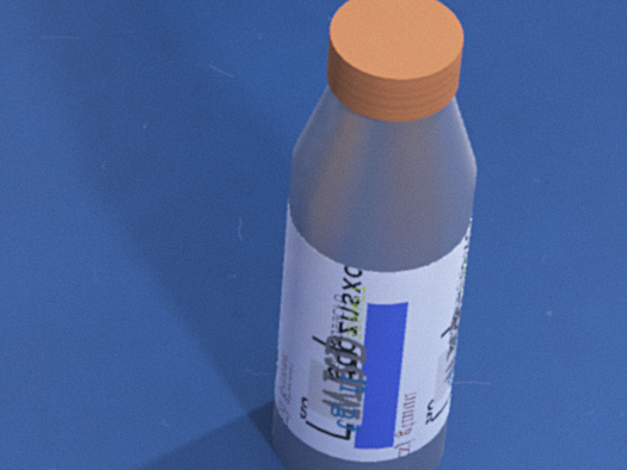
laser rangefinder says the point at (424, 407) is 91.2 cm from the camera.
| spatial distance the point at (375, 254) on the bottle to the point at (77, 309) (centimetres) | 12.7 |
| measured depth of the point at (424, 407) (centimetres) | 91.2 |
